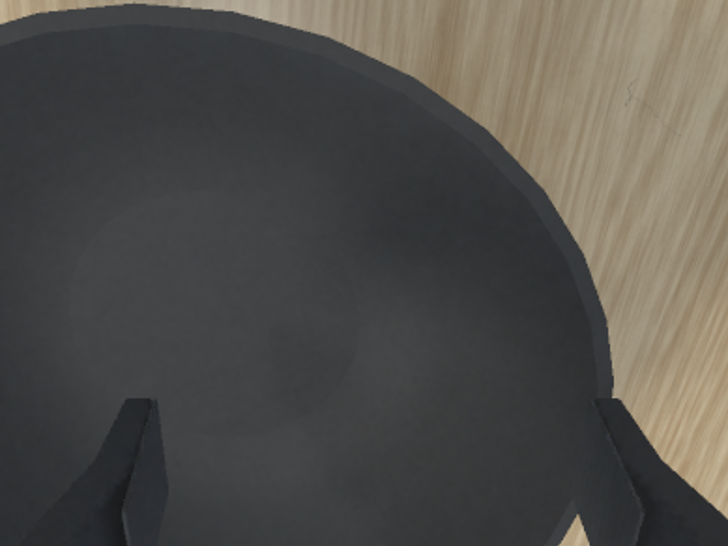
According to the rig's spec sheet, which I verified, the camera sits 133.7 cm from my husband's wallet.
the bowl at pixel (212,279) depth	20.1 cm.
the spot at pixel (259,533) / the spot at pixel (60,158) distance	11.4 cm.
